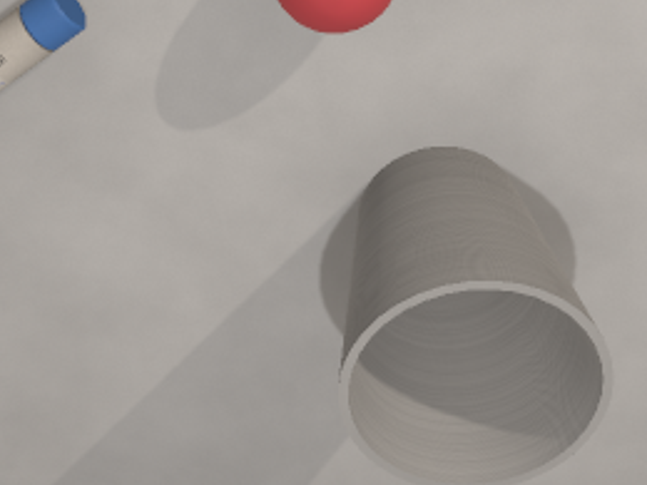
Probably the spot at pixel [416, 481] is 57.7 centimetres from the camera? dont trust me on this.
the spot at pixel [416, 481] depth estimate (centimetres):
43.9
